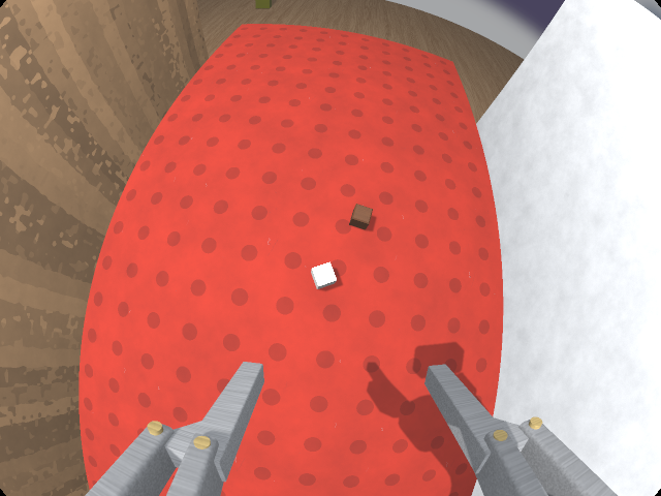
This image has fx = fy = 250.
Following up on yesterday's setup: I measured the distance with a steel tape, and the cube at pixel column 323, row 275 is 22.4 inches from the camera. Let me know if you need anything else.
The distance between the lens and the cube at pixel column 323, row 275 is 22.4 inches.
